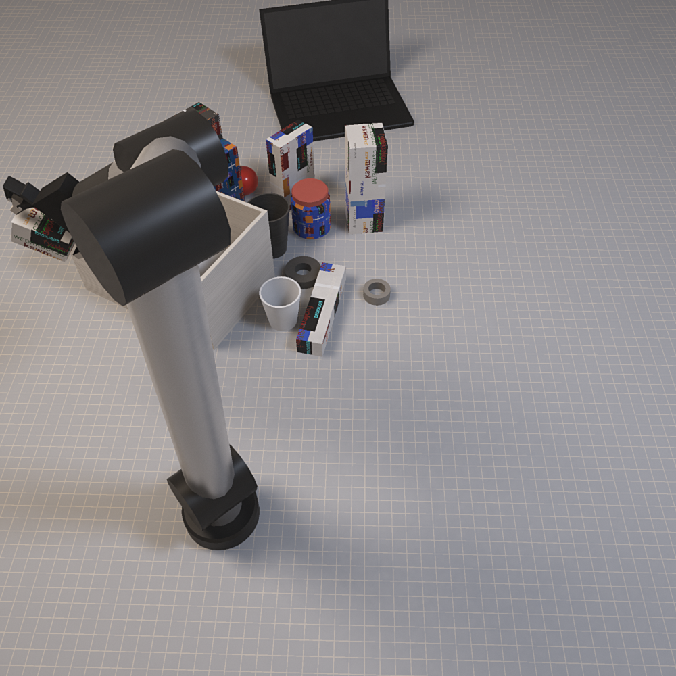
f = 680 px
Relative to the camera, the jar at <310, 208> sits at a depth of 131 centimeters.
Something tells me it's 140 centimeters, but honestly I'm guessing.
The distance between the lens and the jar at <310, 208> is 131 centimeters.
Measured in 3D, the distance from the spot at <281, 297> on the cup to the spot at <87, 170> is 62 centimeters.
